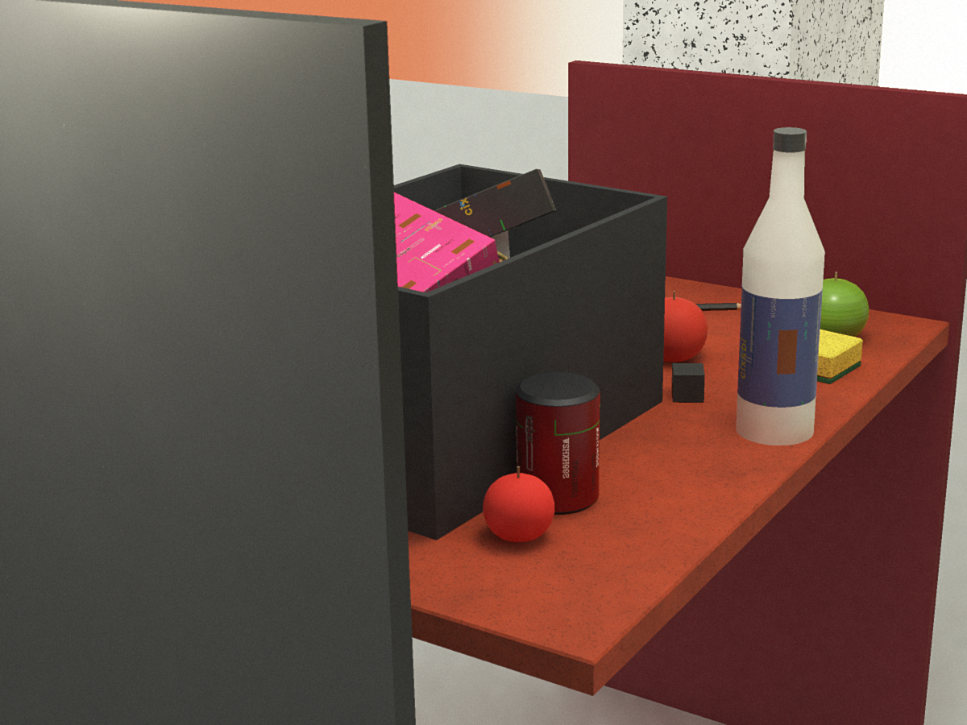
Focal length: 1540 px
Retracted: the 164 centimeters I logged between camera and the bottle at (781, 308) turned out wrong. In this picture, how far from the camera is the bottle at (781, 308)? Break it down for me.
Physical size ≈ 7.4 cm
Edge pixels: (742, 284), (822, 288)
Apparent size = √((822 − 742)² + (288 − 284)²) = 80 px
Depth = focal length × physical size / apparent size = 1540 × 7.4 / 80 = 142.4 cm
